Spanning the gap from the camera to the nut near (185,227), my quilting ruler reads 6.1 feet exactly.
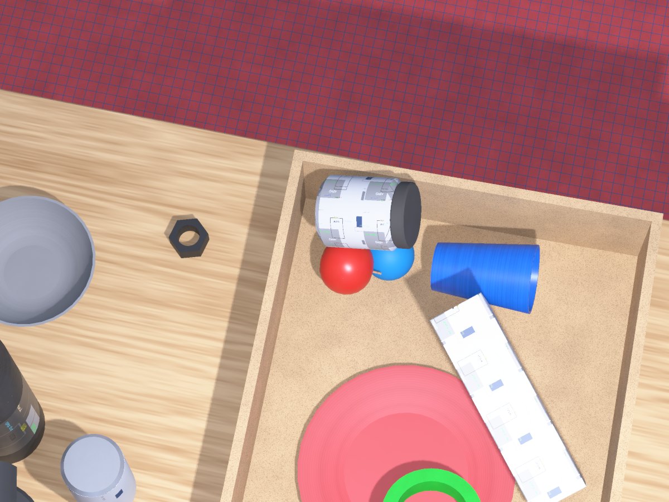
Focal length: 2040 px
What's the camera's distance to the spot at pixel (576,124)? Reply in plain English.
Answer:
It's 8.5 feet away.
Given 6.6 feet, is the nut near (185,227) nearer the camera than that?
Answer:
Yes
